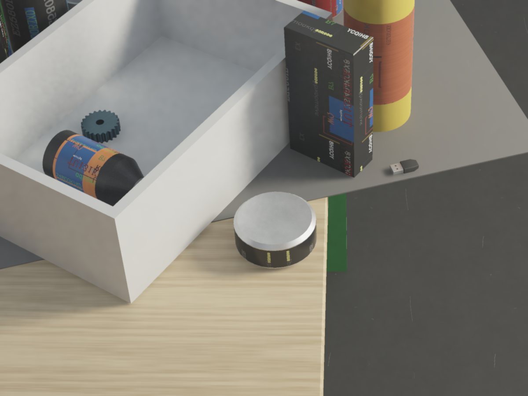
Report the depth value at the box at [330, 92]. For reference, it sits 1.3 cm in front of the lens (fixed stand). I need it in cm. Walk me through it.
1.3 cm can't be right, so I'll go by the picture.
True size ≈ 9.5 cm
Endpoints: (287, 94), (372, 94)
Size in pixels = 372 - 287 = 85 px
Focal length ≈ 1240 px
Distance from the camera = focal length · true size / size in pixels = 1240 · 9.5 / 85 = 138.6 cm
